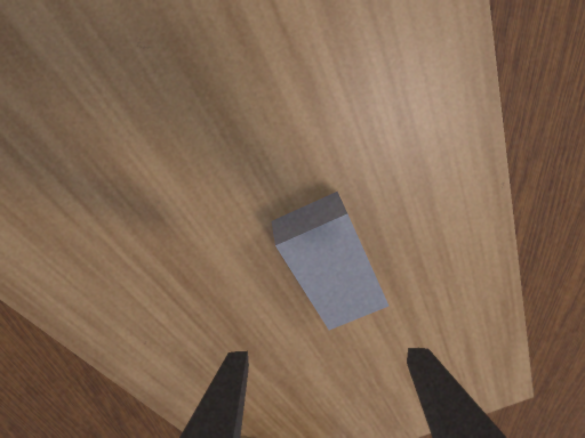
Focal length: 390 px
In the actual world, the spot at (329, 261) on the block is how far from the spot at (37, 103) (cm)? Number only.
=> 11.7
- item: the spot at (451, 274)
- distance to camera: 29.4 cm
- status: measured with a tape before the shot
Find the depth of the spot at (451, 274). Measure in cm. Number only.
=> 29.4
